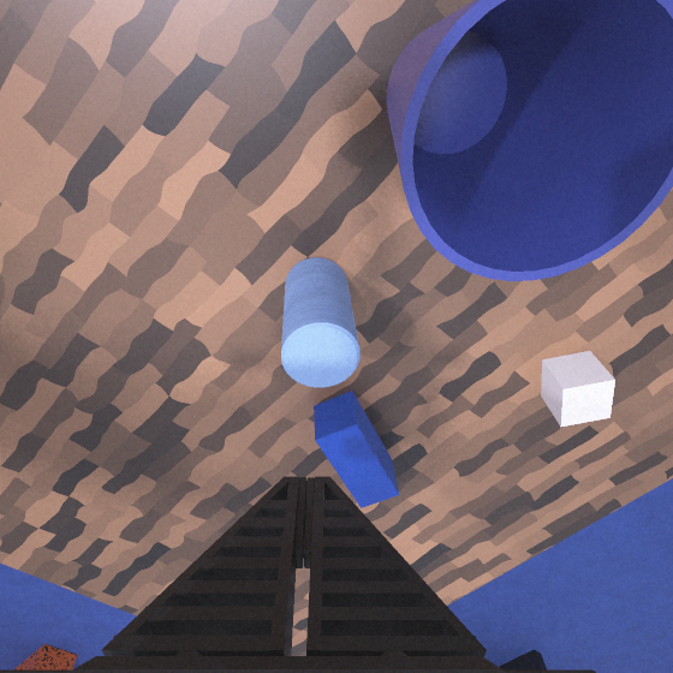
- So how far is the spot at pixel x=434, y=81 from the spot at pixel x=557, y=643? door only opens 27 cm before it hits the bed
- 232.5 cm
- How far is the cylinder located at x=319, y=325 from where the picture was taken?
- 18.7 cm
